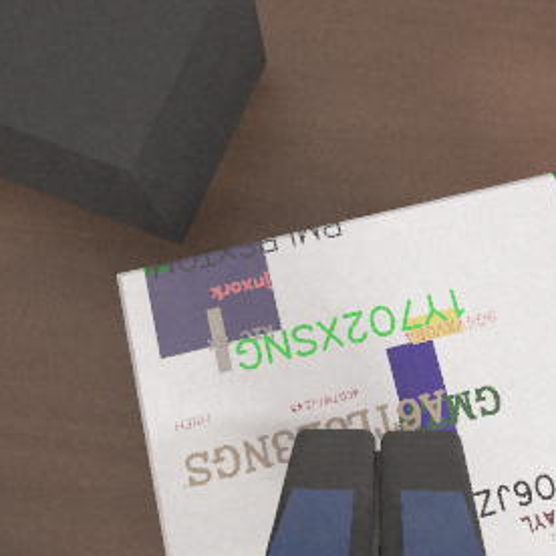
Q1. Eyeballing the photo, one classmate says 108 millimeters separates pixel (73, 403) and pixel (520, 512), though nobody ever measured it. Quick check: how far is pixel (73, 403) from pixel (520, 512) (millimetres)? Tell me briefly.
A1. About 94 mm apart.

